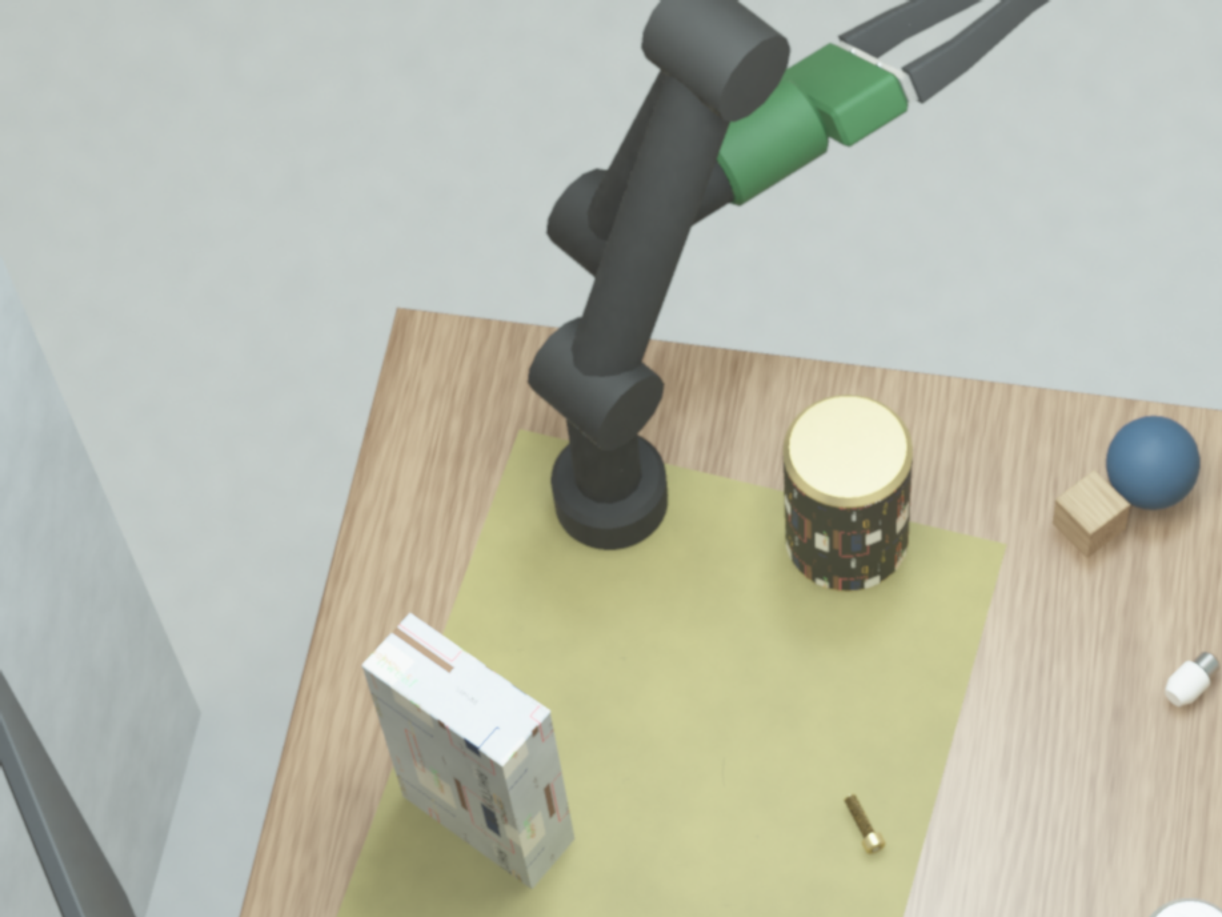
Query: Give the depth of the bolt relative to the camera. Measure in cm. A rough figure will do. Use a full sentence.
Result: In camera coordinates, the bolt has a depth of 167 centimetres.
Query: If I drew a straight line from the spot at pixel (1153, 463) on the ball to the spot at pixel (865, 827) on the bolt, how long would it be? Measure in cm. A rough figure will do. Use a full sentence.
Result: The Euclidean distance from the spot at pixel (1153, 463) on the ball to the spot at pixel (865, 827) on the bolt measures 28 centimetres.
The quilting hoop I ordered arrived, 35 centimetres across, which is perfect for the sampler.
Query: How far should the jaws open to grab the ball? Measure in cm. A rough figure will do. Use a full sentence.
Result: The span of the ball from edge to edge is 5 centimetres.
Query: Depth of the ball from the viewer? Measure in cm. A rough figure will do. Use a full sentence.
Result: In camera coordinates, the ball has a depth of 173 centimetres.
